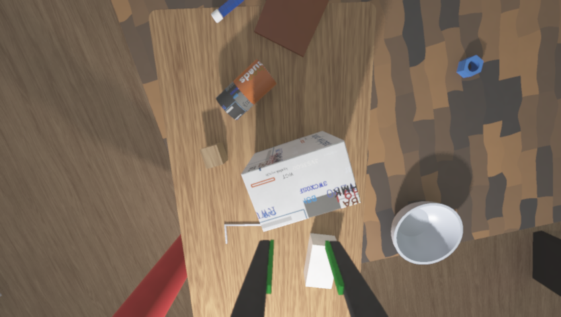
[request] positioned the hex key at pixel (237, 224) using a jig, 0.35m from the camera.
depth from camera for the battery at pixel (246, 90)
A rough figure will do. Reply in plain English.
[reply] It's 0.27m away.
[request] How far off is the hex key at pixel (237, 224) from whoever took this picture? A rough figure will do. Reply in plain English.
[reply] From what you told me, 0.35m.
